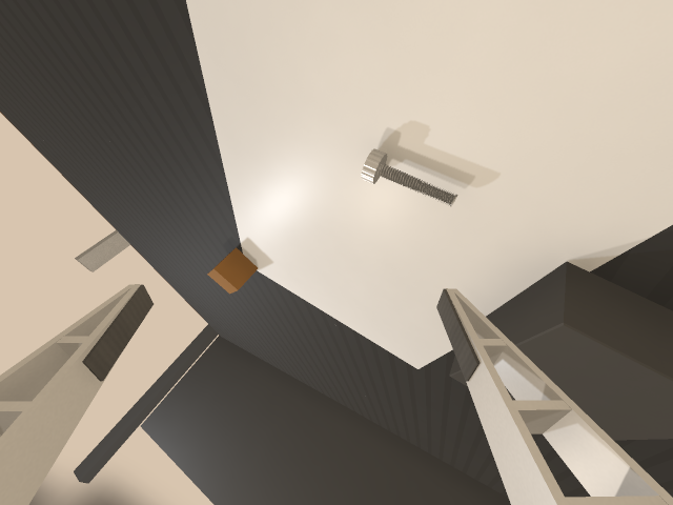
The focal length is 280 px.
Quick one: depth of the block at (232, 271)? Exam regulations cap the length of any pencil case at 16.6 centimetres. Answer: 37.8 centimetres.
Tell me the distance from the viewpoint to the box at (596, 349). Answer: Estimated at 13.6 centimetres.
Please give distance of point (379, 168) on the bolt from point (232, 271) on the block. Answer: Around 27.9 centimetres.
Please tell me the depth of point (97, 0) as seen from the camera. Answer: Point (97, 0) sits about 20.4 centimetres away.
